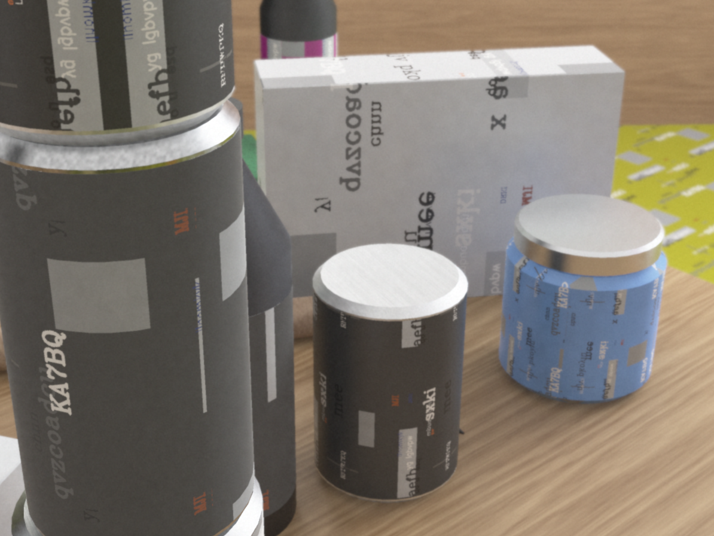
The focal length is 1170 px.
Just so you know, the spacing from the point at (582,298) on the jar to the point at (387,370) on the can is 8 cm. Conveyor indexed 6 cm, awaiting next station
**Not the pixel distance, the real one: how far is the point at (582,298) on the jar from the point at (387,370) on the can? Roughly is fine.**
8 cm

